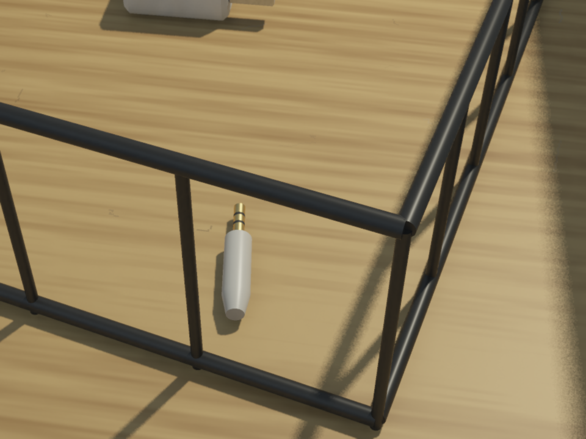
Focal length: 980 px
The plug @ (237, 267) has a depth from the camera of 27.8 cm.
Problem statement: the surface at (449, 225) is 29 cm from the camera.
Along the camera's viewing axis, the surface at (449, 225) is 29 cm out.
